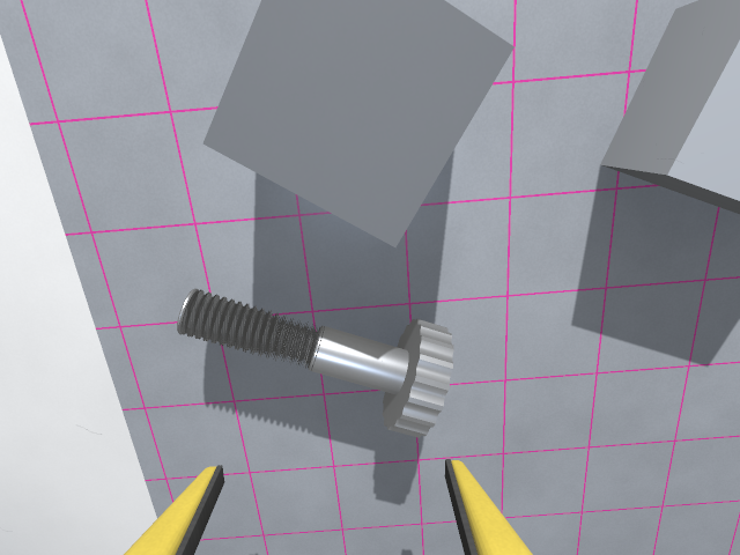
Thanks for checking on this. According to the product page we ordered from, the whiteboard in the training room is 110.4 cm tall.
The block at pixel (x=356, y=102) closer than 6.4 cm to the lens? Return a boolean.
false
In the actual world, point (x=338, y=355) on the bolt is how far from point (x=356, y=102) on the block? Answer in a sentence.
Measured point to point, point (x=338, y=355) on the bolt and point (x=356, y=102) on the block are 7.8 cm apart.
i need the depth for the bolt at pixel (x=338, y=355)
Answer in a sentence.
The z-distance from the camera to the bolt at pixel (x=338, y=355) is 13.7 cm.
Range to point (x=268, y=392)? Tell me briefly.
Point (x=268, y=392) sits 17.1 cm from the camera.
